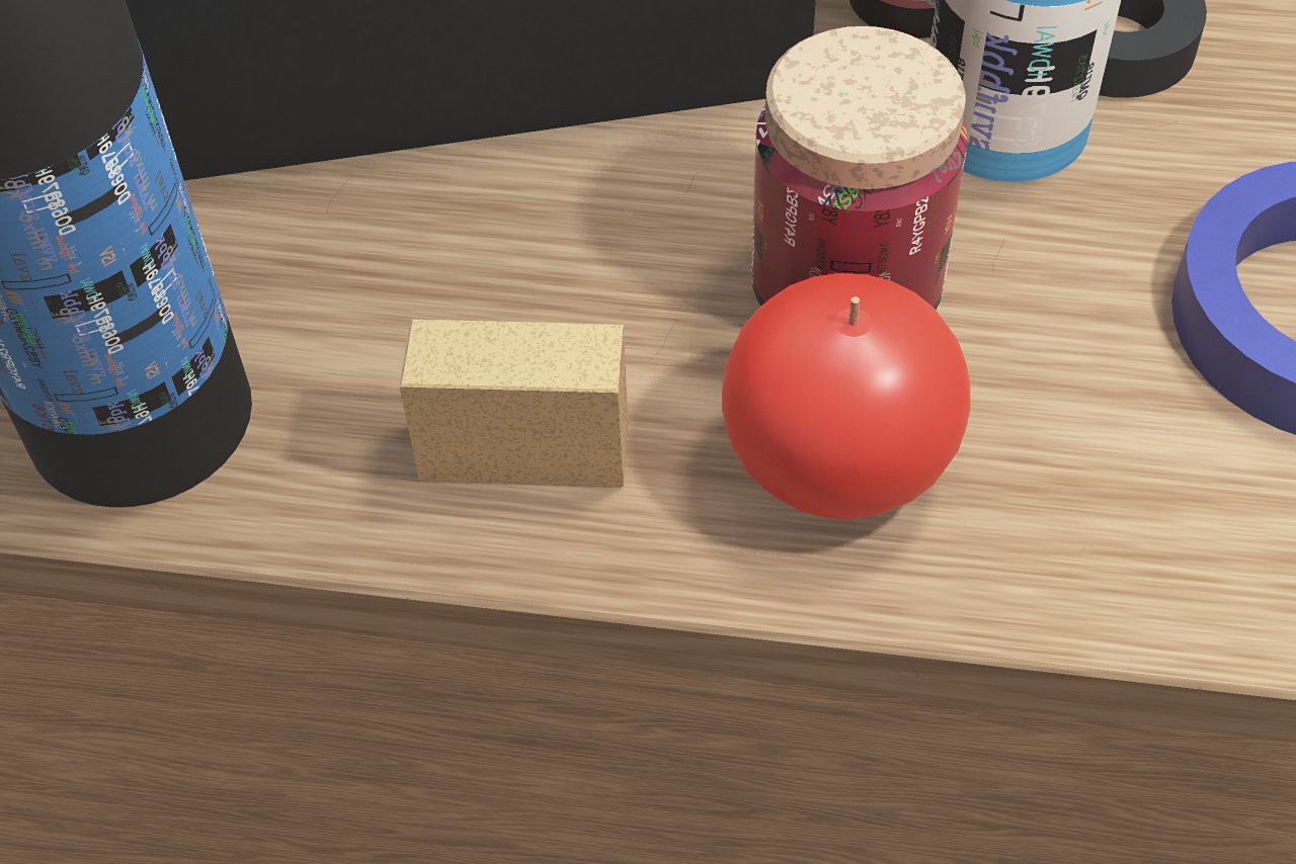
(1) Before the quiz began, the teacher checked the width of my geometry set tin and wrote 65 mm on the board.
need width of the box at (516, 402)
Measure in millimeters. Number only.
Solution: 70
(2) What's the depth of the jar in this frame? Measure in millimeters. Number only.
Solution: 549
